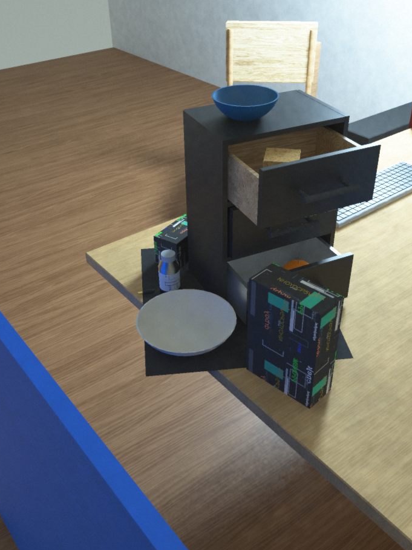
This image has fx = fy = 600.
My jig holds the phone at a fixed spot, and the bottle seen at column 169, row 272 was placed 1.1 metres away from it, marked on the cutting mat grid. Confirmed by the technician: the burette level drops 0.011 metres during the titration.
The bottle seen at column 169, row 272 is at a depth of 1.1 metres.
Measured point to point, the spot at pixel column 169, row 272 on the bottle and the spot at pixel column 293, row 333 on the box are 0.327 metres apart.
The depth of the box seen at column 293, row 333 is 0.851 metres.
